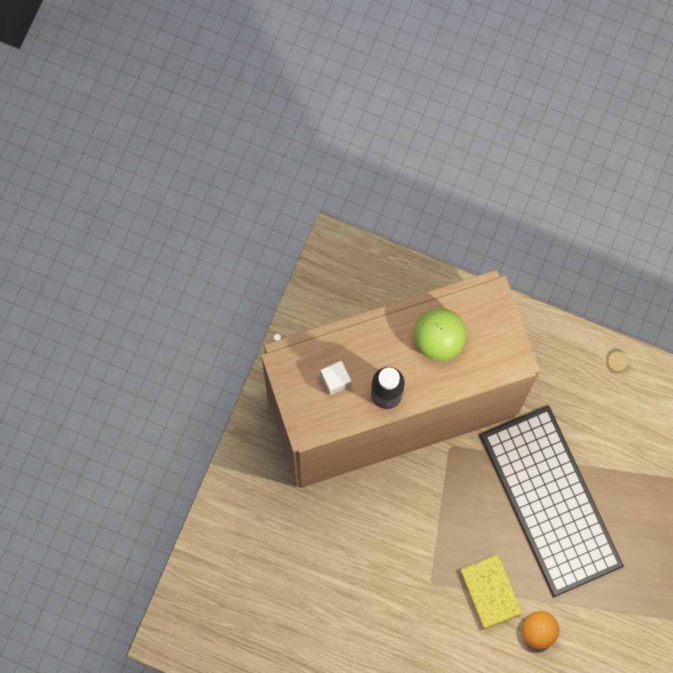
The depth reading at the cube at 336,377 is 3.21 m.
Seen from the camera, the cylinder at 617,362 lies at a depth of 3.61 m.
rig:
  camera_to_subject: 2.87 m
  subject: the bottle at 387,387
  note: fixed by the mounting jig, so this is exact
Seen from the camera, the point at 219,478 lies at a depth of 3.3 m.
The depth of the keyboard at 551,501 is 3.27 m.
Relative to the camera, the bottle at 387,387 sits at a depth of 2.87 m.
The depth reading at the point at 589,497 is 3.28 m.
